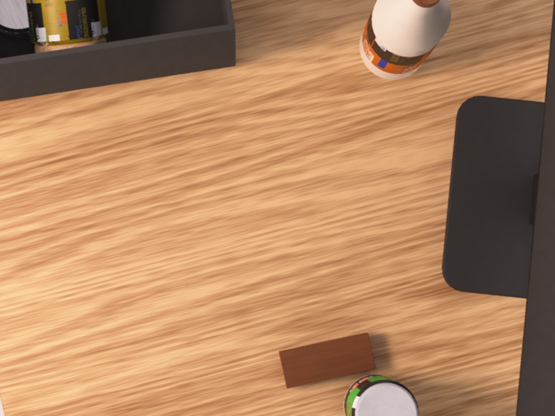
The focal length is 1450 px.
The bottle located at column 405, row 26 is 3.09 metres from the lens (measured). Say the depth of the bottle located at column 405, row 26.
3.09 metres
